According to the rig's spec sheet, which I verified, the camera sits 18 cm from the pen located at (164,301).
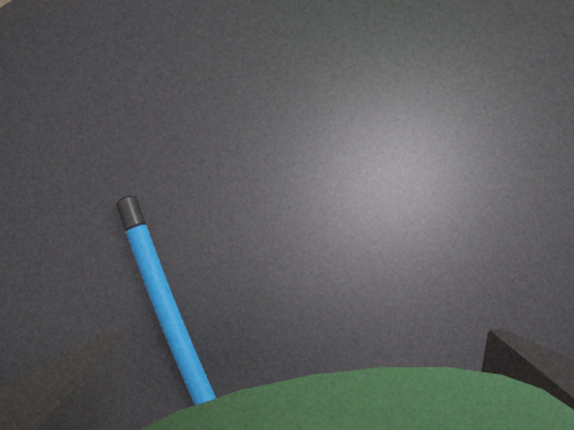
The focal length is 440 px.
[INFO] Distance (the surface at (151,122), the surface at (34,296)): 9.9 cm
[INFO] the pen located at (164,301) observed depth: 18 cm
